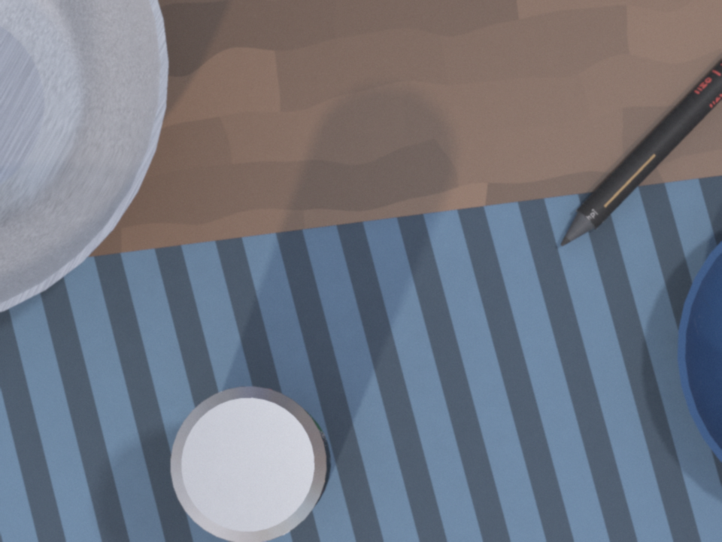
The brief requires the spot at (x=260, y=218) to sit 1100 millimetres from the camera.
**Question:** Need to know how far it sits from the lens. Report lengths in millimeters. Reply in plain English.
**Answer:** It's 810 millimetres away.

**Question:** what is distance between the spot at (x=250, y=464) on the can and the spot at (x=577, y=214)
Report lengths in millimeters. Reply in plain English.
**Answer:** It's about 205 millimetres.

